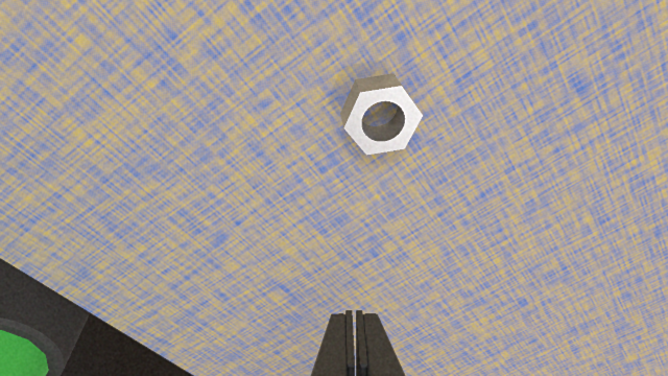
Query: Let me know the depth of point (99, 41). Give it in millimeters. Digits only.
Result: 227
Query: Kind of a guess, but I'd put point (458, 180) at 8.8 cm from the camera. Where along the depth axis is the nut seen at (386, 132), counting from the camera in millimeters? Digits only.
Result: 259
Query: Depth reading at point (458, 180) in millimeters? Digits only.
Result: 296
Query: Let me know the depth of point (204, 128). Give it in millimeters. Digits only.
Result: 259
